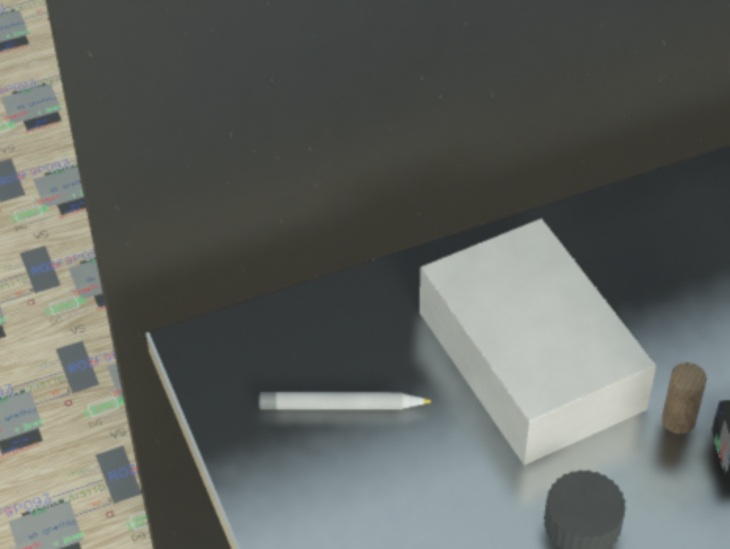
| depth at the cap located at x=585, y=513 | 1.28 m |
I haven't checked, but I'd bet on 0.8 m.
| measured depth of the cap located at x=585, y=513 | 1.28 m |
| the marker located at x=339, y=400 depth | 1.36 m |
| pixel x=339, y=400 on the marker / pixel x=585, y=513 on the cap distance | 0.22 m |
